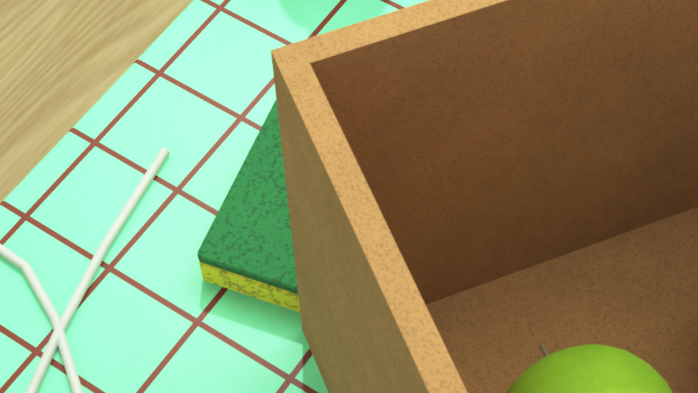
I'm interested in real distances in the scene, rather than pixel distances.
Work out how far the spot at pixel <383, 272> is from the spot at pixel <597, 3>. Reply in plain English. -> ~15.7 cm
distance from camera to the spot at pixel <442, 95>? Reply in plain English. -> Somewhere near 56.2 cm.
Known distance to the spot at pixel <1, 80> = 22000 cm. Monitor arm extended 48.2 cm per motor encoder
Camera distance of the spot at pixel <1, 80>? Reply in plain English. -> About 165.1 cm, going by the photo. Is 22000 cm a typo?
